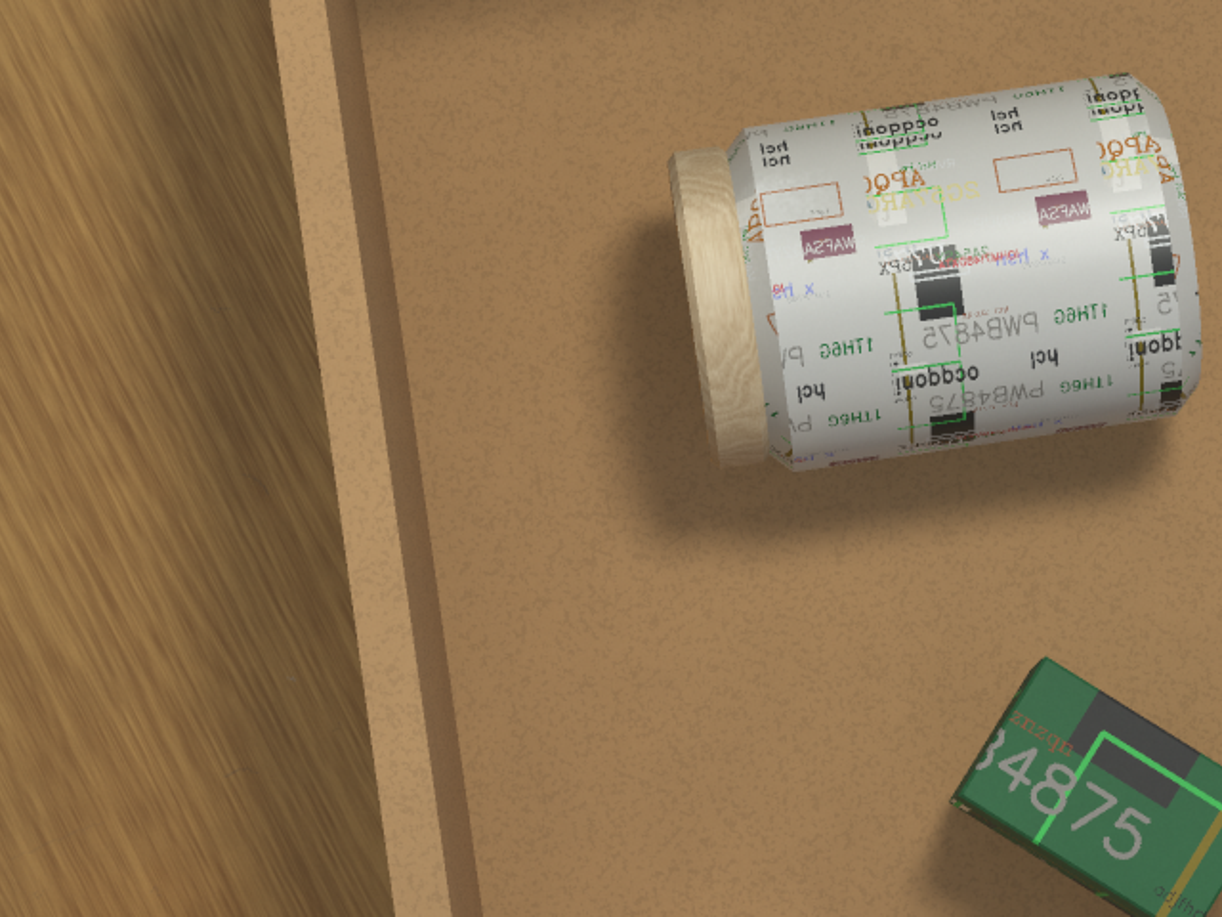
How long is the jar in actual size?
12.2 centimetres.
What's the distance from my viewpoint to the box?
103.6 centimetres.
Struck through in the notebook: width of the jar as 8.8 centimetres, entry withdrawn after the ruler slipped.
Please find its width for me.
8.5 centimetres.
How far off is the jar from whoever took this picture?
101.9 centimetres.
